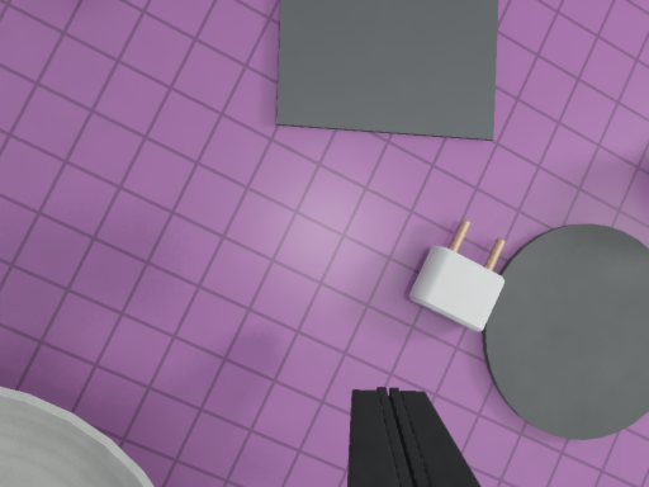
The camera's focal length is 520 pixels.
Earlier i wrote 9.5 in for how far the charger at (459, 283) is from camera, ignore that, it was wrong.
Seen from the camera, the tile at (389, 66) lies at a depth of 9.3 in.
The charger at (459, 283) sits 9 in from the camera.
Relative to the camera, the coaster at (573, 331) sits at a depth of 9.9 in.
